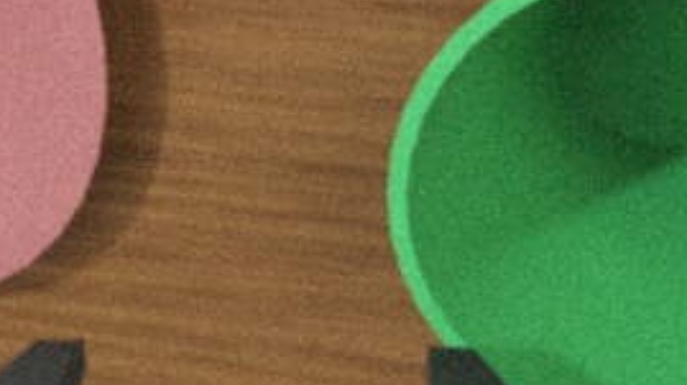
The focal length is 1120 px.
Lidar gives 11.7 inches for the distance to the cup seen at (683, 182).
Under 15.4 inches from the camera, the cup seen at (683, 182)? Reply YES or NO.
YES
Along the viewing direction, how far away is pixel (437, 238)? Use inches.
approx. 9.2 inches
